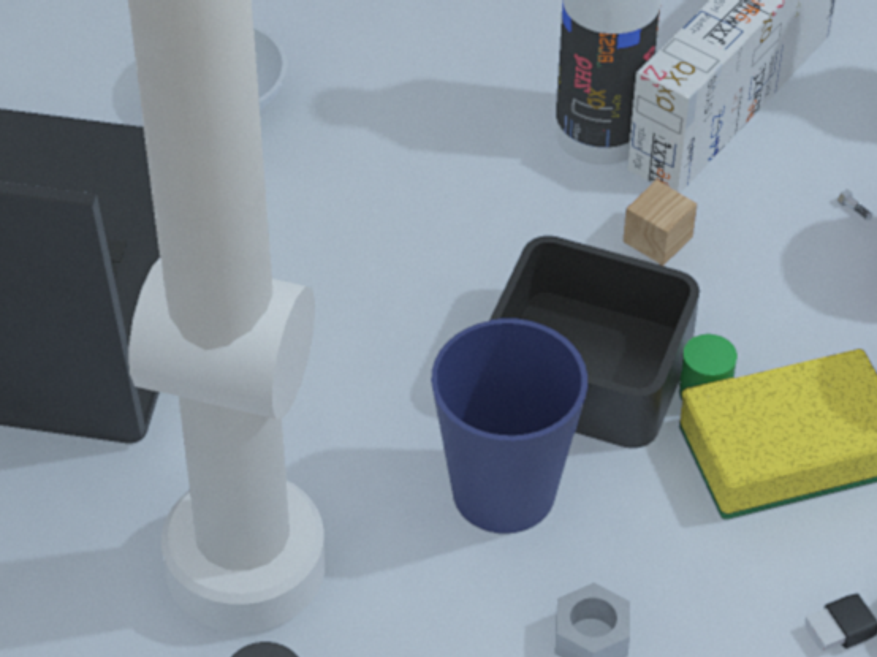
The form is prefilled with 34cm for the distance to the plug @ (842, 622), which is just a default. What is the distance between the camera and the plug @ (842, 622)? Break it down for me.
Real span ≈ 3.4 cm
Opposite edges: (812, 636), (871, 611)
Apparent span = √((871 − 812)² + (636 − 611)²) = 64 px
Focal length ≈ 2460 px
Distance from the camera = focal length × real span ÷ apparent span = 2460 × 3.4 ÷ 64 = 130.7 cm
